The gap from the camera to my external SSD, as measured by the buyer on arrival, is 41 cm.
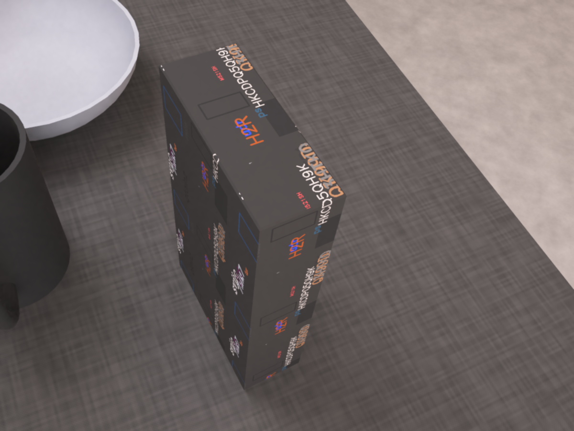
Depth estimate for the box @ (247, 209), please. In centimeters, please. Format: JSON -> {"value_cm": 21.9}
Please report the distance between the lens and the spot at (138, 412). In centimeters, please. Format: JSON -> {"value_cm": 33.9}
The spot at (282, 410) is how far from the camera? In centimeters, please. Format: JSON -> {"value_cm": 34.7}
